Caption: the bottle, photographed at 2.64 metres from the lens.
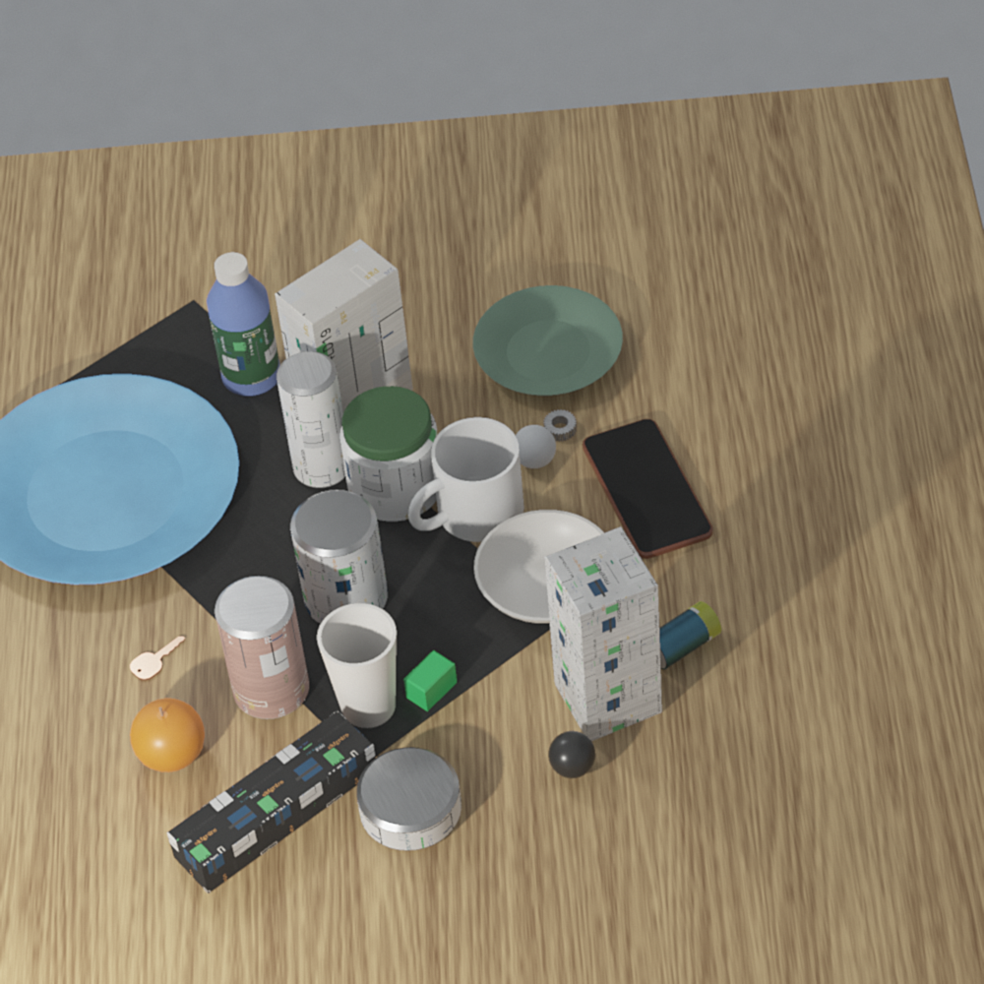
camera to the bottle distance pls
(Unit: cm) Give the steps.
Depth ≈ 264.0 cm (as stated)
There's nothing to calculate: the depth is 264.0 cm.
